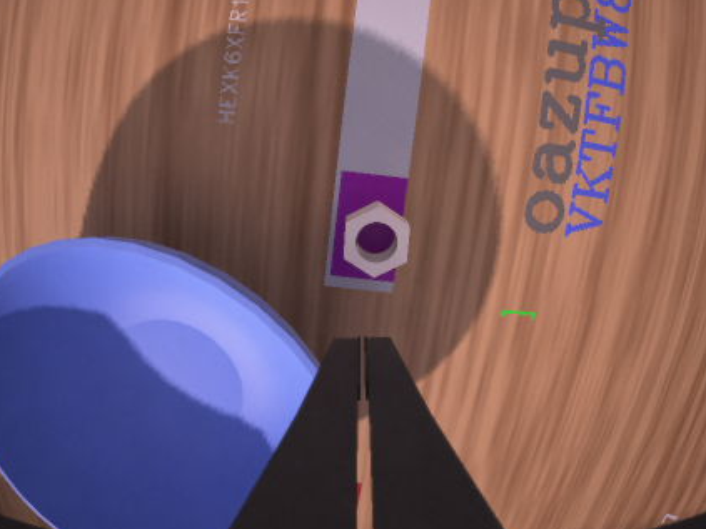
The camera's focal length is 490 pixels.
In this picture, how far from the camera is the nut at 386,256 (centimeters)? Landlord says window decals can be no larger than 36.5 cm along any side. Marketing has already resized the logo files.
About 20.2 cm.
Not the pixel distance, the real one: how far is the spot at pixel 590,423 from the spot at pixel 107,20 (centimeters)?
About 31.5 cm.
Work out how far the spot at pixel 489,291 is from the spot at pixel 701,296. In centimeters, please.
About 12.7 cm.
